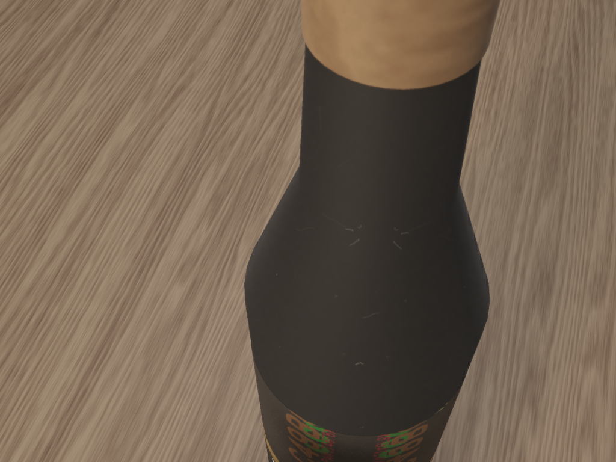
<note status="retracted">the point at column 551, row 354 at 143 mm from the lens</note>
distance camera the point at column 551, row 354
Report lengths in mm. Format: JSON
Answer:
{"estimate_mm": 314}
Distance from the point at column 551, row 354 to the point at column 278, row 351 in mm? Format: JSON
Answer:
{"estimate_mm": 194}
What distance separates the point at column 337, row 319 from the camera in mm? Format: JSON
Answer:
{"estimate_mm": 145}
